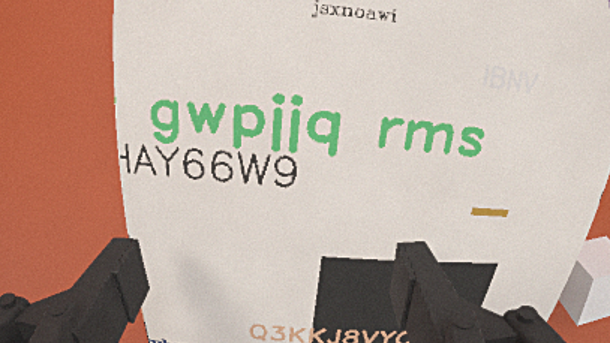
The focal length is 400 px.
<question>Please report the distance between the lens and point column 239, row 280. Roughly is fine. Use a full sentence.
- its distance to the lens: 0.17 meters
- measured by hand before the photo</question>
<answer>The distance from the camera to point column 239, row 280 is 0.17 meters.</answer>
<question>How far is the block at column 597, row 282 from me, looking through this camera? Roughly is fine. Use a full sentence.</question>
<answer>Measured from the camera, the block at column 597, row 282 is 0.17 meters away.</answer>
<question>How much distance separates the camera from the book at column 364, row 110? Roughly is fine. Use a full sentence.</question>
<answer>The distance between the lens and the book at column 364, row 110 is 0.14 meters.</answer>
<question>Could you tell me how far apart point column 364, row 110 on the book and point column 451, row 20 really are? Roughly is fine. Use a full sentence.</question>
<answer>As the crow flies, point column 364, row 110 on the book to point column 451, row 20 is 0.04 meters.</answer>
